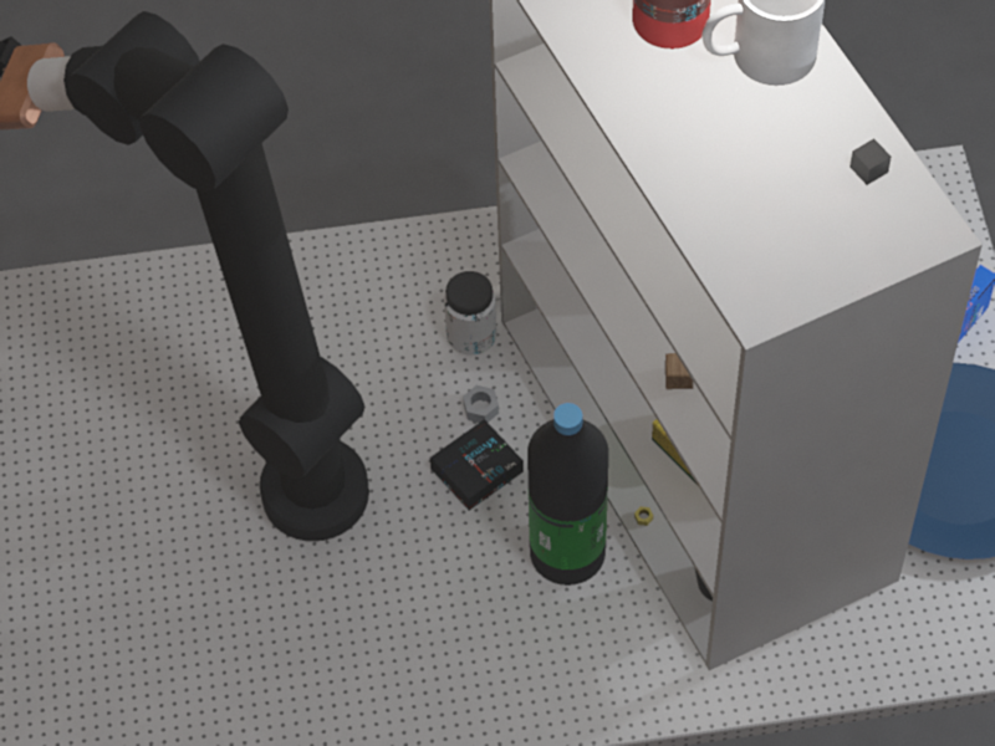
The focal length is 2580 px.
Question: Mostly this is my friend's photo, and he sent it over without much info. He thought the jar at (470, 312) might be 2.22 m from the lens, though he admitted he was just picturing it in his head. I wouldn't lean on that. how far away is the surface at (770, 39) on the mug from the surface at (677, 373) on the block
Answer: My estimate is 0.41 m.

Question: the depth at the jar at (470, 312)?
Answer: The jar at (470, 312) sits about 3.03 m away.

